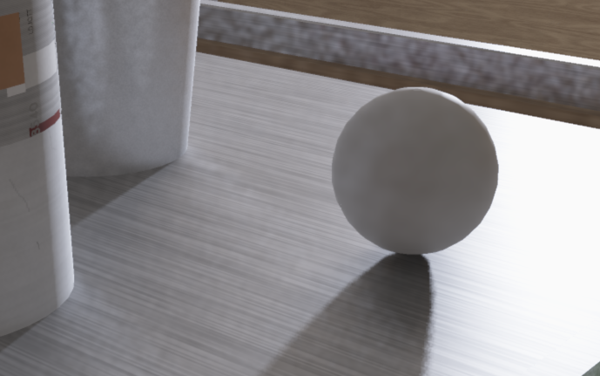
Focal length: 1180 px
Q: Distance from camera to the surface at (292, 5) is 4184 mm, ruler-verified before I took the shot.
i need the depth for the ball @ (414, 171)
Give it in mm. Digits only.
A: 263
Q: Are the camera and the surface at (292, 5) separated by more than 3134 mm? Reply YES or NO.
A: YES
